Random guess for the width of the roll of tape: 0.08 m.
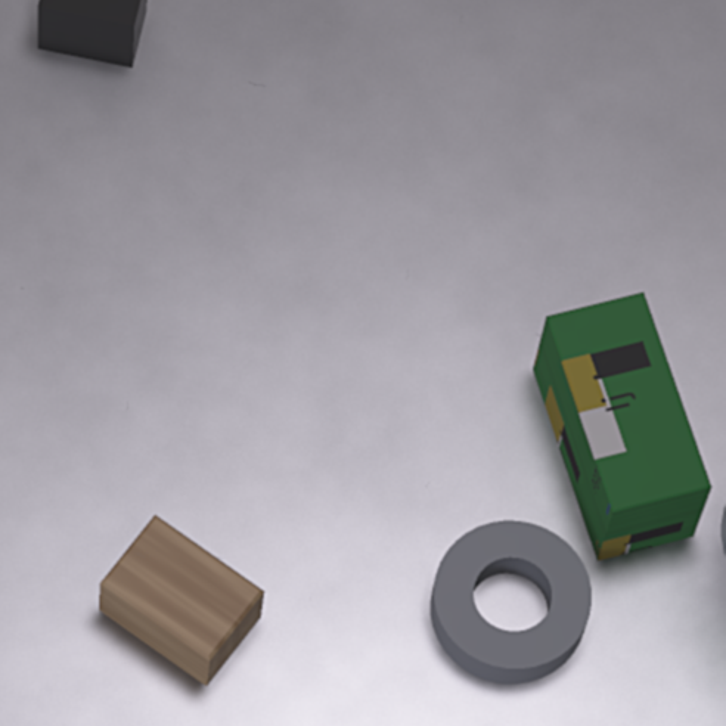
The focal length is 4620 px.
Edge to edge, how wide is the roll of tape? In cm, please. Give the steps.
Depth ≈ 188.3 cm
Endpoints: (436, 577), (585, 627)
Apparent size = √((585 − 436)² + (627 − 577)²) = 157 px
Actual size = depth × apparent size ÷ focal length = 188.3 × 157 ÷ 4620 = 6.4 cm
